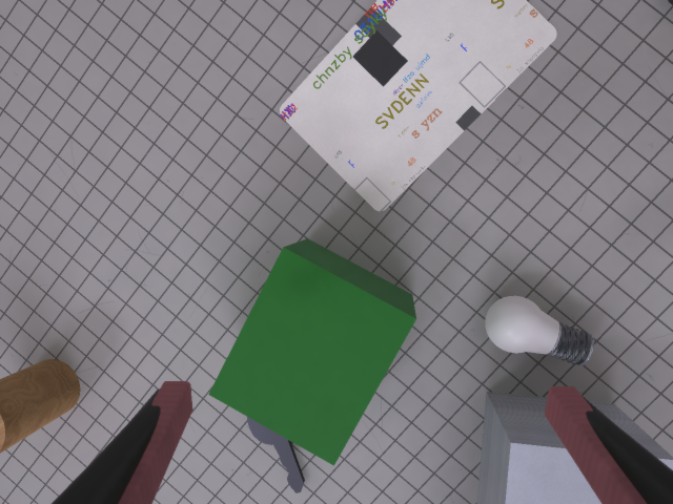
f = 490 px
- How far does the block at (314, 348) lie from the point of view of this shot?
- Roughly 14.5 cm
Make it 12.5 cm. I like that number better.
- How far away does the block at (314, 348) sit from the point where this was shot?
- Roughly 14.5 cm
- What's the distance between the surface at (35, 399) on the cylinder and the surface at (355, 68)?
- Roughly 16.6 cm
